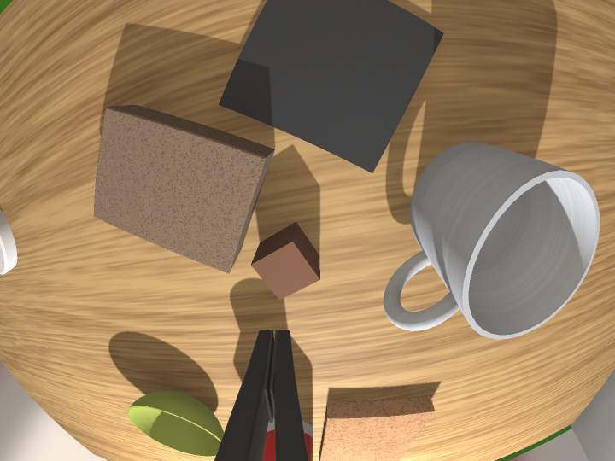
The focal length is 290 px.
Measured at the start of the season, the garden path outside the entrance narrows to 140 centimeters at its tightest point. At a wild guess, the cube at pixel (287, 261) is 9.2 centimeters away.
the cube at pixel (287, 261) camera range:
16 centimeters
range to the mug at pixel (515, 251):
16.2 centimeters
